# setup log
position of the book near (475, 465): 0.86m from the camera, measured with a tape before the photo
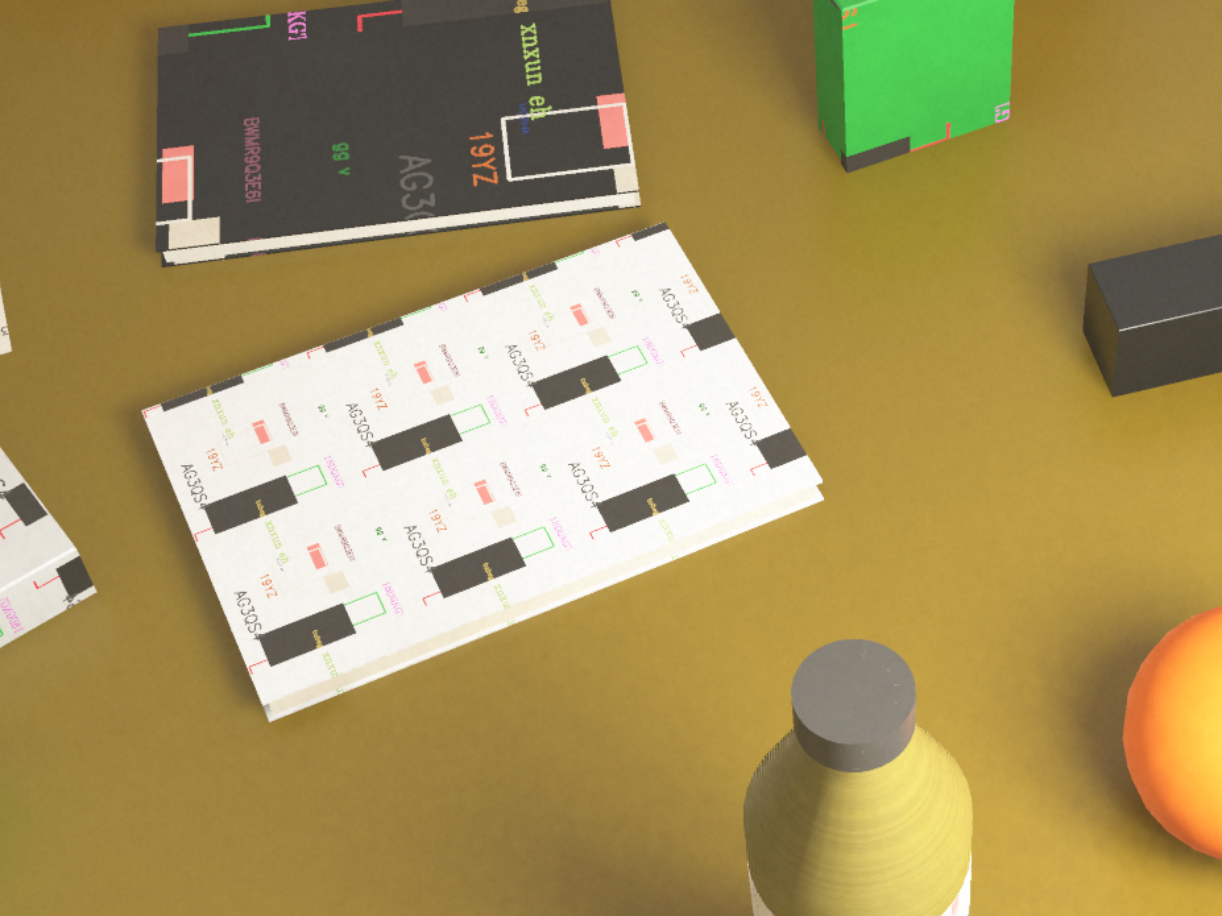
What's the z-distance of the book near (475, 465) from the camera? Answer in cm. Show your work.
Distance from the camera ≈ 86.0 cm (your figure)
There's nothing to calculate: the depth is 86.0 cm.
